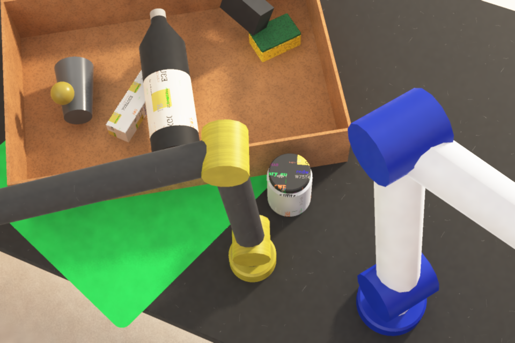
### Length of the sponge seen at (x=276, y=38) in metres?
That's around 0.1 metres.

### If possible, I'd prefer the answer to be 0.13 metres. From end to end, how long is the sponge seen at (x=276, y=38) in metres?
I'd say 0.1 metres.

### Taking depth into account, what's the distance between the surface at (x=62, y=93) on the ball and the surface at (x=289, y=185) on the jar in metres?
About 0.45 metres.

